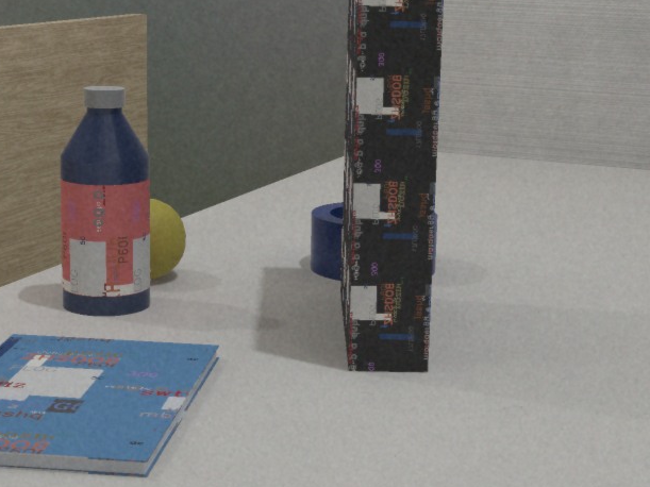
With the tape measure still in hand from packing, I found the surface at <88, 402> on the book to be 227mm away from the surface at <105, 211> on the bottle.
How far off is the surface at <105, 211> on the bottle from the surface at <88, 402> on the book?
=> 227mm
